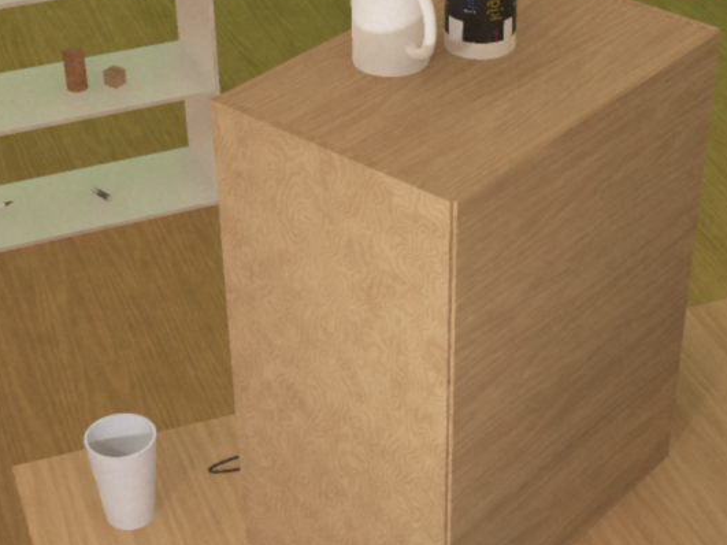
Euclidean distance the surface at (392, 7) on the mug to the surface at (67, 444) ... 1.67m.
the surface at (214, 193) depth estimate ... 3.52m.
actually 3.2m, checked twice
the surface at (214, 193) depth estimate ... 3.2m.
